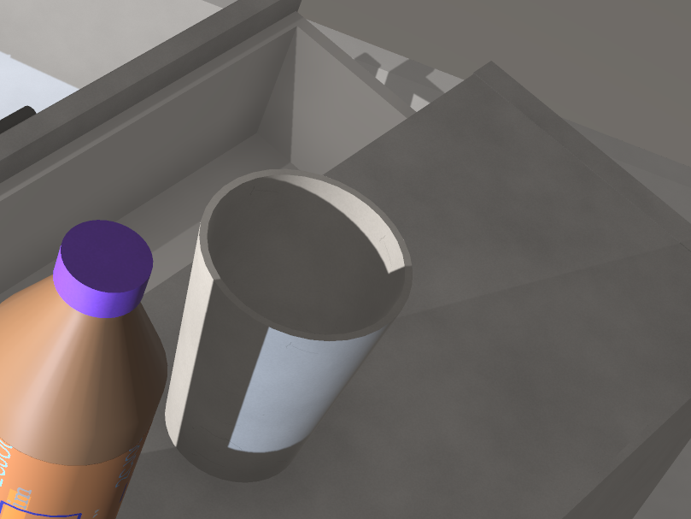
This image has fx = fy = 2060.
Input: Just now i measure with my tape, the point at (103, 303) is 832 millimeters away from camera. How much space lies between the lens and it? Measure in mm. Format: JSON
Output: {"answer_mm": 832}
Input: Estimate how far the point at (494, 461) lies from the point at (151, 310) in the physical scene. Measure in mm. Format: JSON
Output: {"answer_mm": 205}
